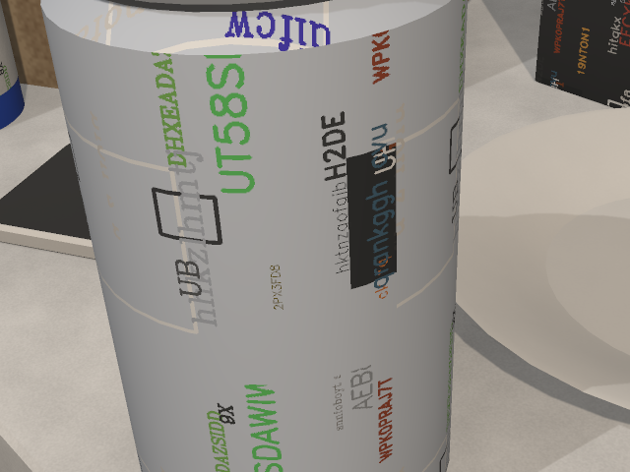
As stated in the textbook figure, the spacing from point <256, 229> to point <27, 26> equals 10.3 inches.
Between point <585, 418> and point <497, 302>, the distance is 1.3 inches.
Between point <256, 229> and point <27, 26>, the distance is 10.3 inches.
